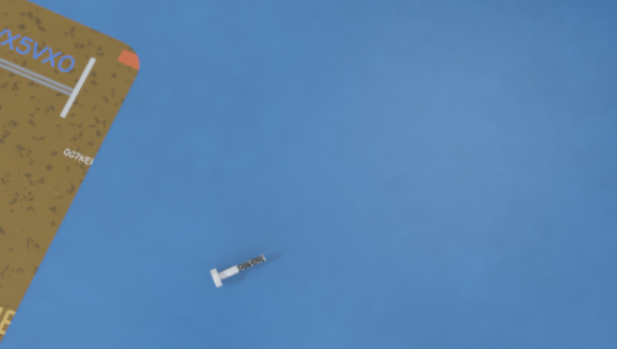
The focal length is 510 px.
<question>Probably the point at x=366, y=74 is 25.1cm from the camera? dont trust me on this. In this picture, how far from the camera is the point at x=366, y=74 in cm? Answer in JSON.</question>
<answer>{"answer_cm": 31.5}</answer>
